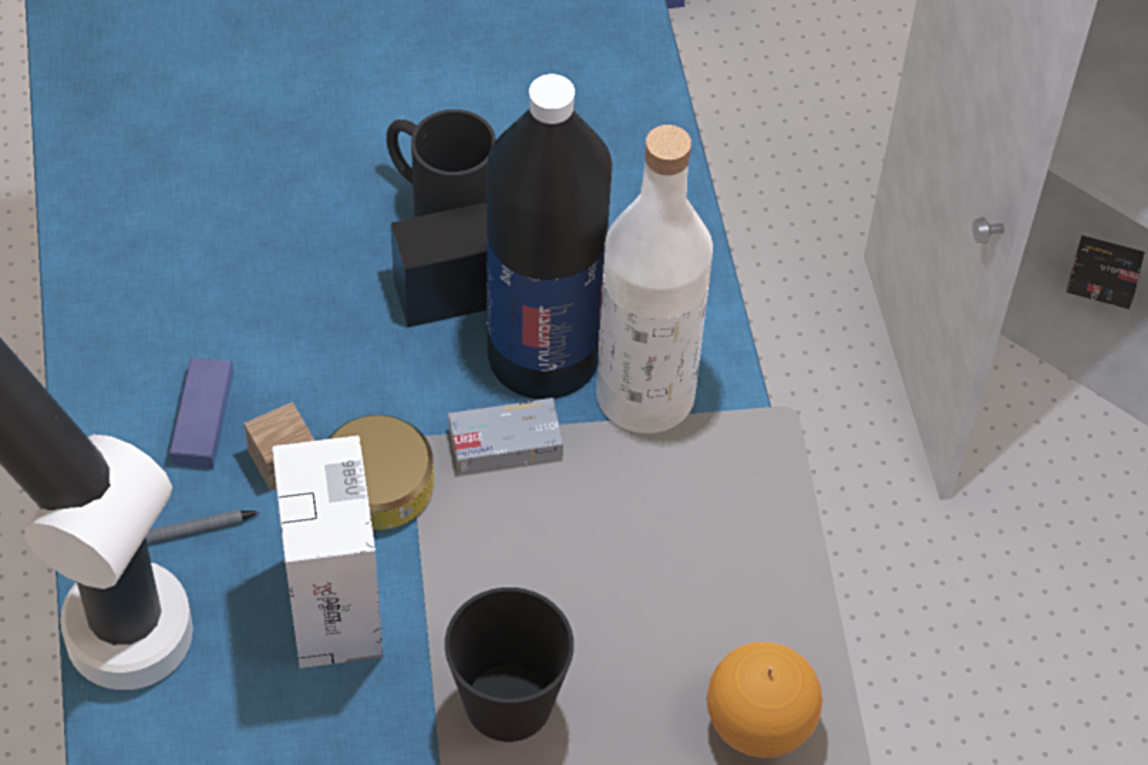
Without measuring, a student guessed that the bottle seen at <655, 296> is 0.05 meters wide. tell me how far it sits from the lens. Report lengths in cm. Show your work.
True size ~ 7.3 cm
Endpoints: (603, 275), (707, 282)
Size in pixels = sqrt((707 - 603)**2 + (282 - 275)**2) = 104 px
Focal length ~ 2450 px
Depth = focal length * true size / size in pixels = 2450 * 7.3 / 104 = 172.0 cm
